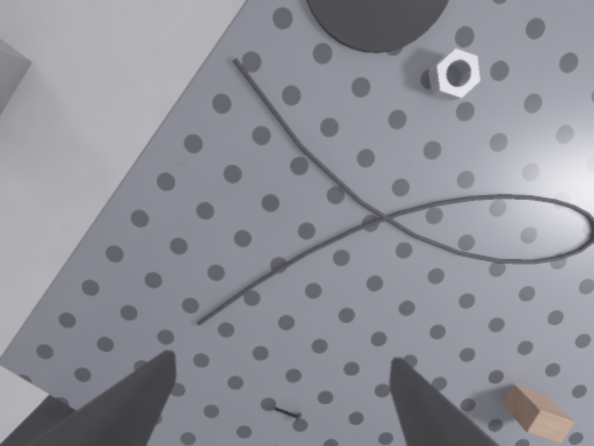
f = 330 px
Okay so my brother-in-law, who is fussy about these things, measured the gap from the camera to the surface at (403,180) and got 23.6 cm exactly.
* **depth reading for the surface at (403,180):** 23.6 cm.
